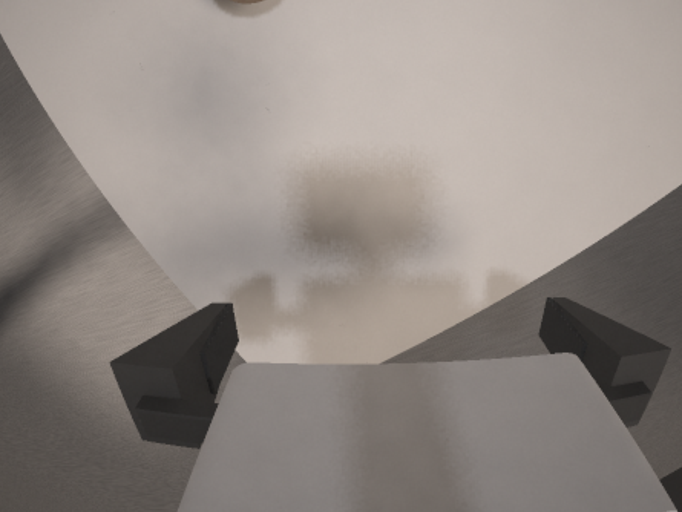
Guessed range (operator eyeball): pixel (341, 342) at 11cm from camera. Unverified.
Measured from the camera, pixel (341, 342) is 24cm away.
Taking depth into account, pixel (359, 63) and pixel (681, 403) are 43cm apart.
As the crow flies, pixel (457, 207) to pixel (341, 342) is 10cm.
